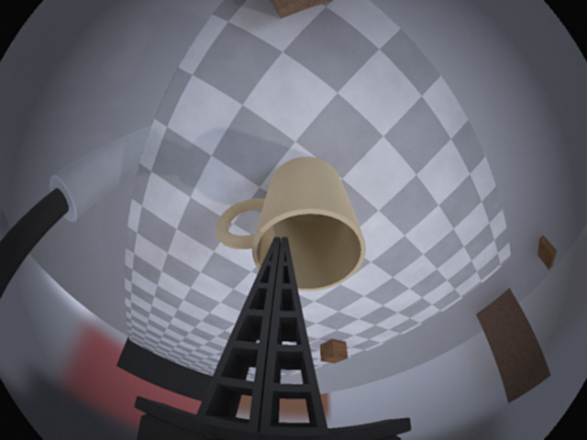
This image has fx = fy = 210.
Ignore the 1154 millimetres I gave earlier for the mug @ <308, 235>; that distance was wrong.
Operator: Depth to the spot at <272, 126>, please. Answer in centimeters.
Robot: 16.3 cm.
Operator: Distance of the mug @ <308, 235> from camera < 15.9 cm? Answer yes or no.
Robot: No.
